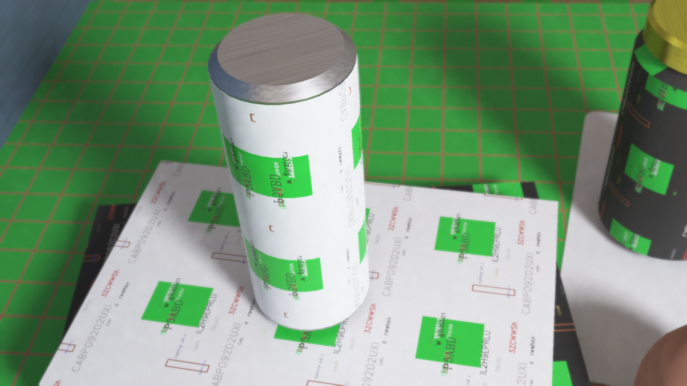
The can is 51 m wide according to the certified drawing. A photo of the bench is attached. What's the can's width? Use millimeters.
That 51 m doesn't fit this picture. I'd estimate 51 millimetres.

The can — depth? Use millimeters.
approximately 292 millimetres

